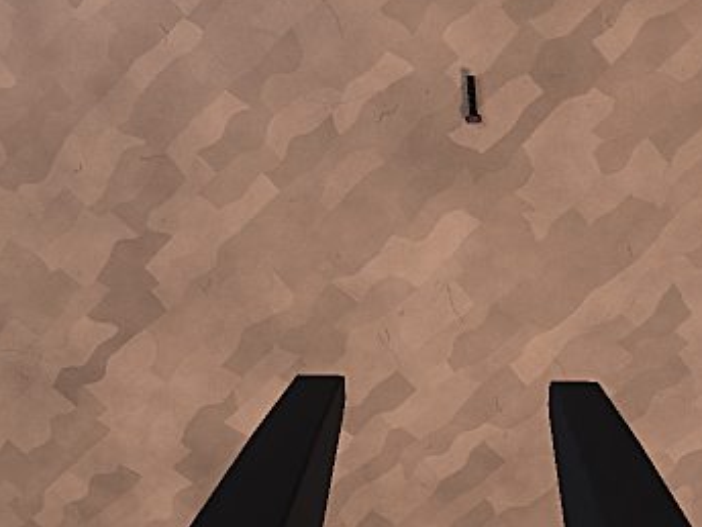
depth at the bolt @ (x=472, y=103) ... 371mm
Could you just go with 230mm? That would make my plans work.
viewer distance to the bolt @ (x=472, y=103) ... 371mm
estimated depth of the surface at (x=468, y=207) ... 392mm
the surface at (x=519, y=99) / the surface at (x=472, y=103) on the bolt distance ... 22mm
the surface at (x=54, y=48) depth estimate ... 399mm
